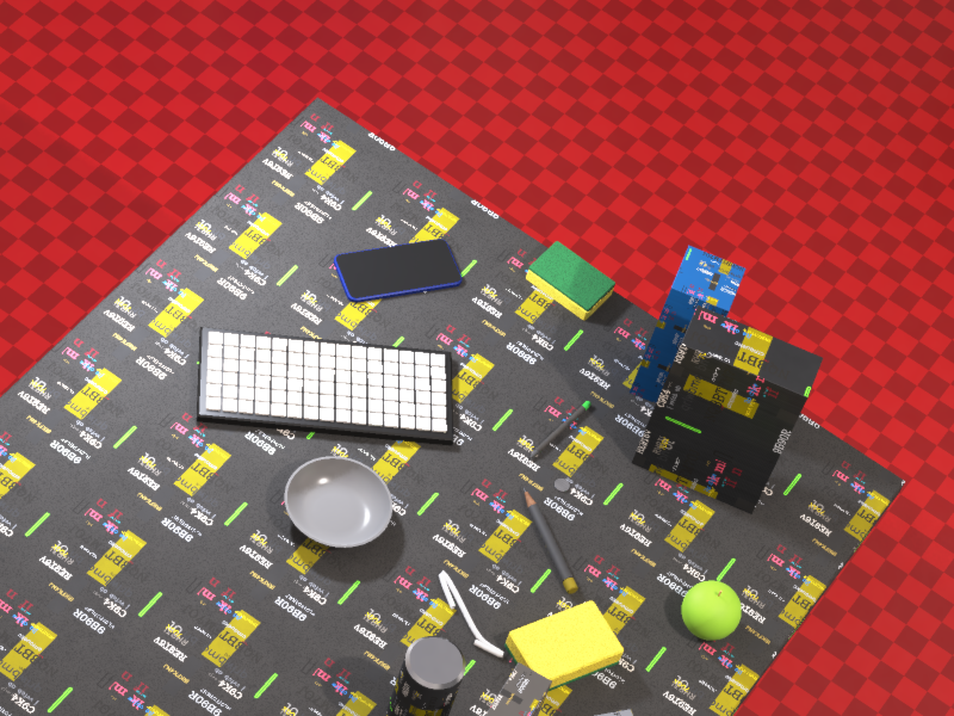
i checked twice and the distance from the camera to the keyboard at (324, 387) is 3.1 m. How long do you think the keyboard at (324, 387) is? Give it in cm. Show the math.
Distance ~ 310.0 cm (as stated)
Edges: (198, 374), (452, 398)
Size in pixels = sqrt((452 - 198)**2 + (398 - 374)**2) = 255 px
Focal length ~ 3060 px
Actual size = distance * size in pixels / focal length = 310.0 * 255 / 3060 = 25.8 cm
